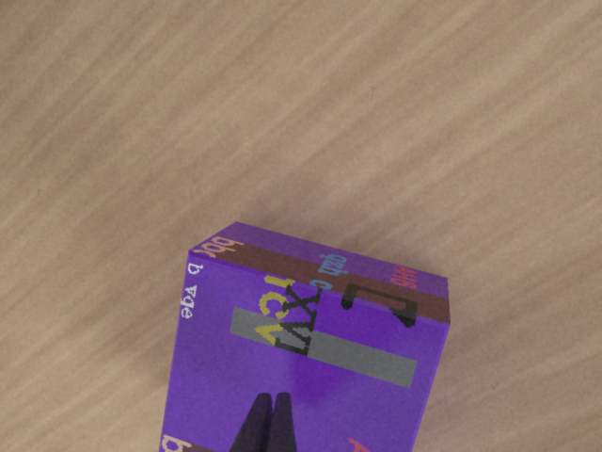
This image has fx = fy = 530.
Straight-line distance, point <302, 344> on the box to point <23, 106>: 11.3 centimeters.
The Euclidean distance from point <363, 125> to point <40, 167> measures 10 centimeters.
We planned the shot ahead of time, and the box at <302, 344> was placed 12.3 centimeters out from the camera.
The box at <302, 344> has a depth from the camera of 12.3 centimeters.
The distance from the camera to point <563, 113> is 12.9 centimeters.
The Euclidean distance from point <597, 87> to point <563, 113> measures 0.9 centimeters.
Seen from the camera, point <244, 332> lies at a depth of 12.6 centimeters.
